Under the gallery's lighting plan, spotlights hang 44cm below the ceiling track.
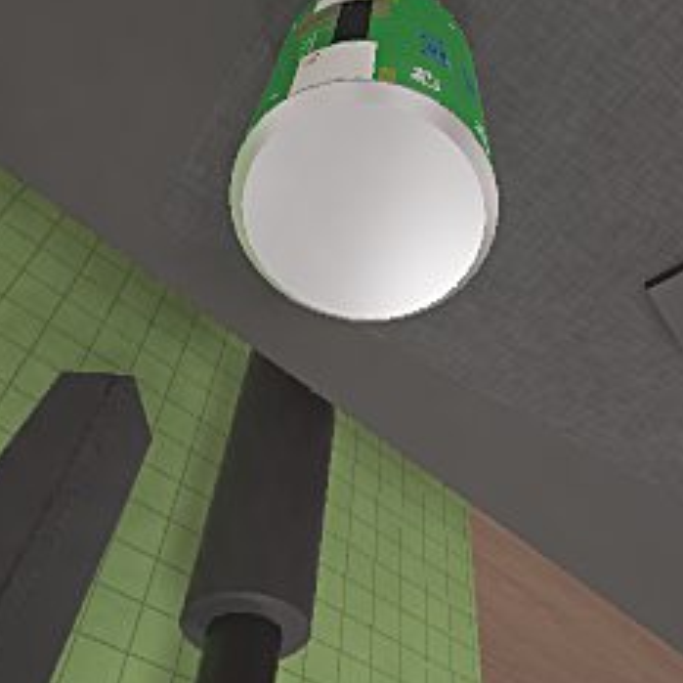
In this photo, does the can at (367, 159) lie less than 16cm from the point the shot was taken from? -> No.
